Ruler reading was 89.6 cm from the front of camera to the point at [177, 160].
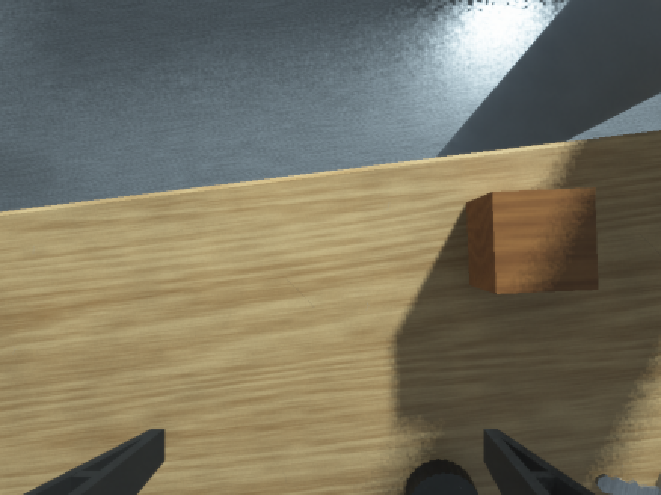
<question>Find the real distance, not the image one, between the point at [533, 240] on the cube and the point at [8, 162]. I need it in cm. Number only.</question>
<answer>107.5</answer>
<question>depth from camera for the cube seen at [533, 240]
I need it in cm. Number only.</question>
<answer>14.1</answer>
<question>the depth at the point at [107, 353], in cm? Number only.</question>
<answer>18.6</answer>
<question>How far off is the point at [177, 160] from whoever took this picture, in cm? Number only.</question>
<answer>89.6</answer>
